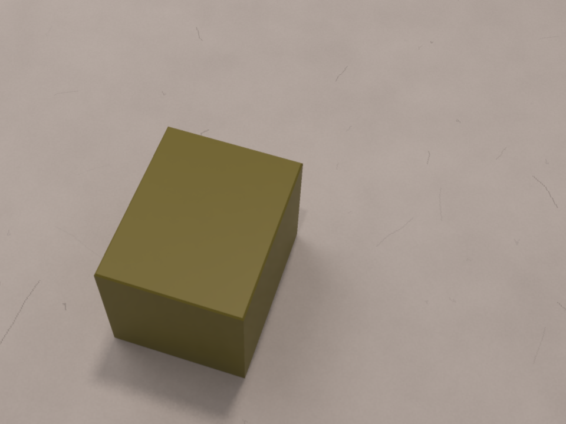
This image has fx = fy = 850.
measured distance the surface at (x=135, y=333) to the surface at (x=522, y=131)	17 cm
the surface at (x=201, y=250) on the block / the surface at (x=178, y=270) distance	0.9 cm
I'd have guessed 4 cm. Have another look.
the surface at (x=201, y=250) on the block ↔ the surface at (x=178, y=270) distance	0.9 cm
